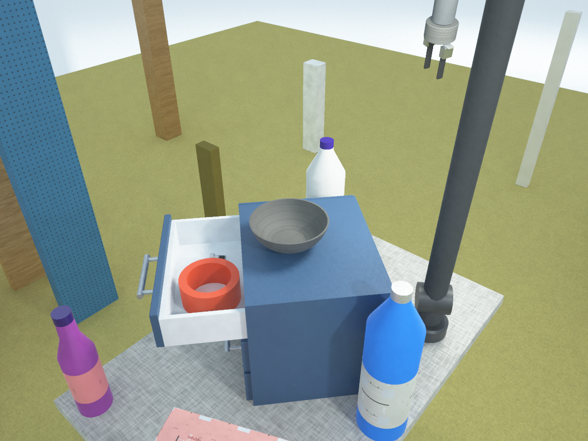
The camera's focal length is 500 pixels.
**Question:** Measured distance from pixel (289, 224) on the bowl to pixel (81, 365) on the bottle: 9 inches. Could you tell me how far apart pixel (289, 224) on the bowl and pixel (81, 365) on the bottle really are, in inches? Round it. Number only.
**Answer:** 9

